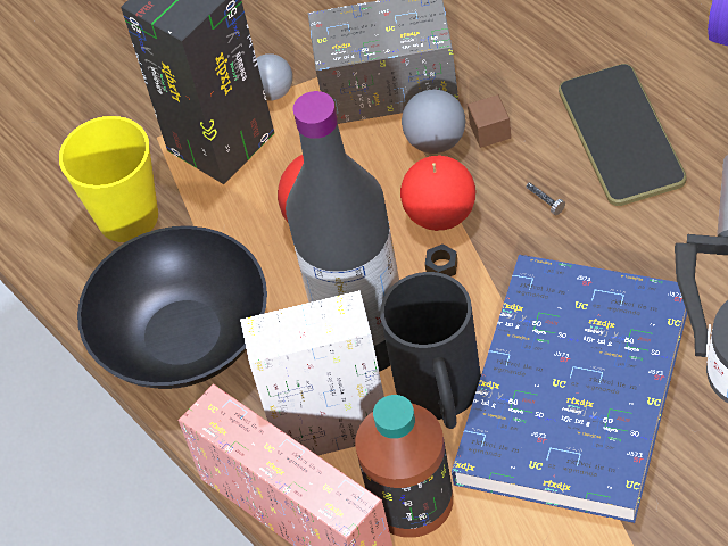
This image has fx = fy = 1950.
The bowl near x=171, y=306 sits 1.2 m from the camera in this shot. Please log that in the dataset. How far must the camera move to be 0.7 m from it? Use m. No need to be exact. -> 0.5 m
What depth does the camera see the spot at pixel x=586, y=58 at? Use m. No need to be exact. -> 1.3 m
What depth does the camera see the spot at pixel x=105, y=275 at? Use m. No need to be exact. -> 1.2 m
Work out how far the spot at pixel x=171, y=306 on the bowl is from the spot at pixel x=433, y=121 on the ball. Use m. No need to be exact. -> 0.2 m
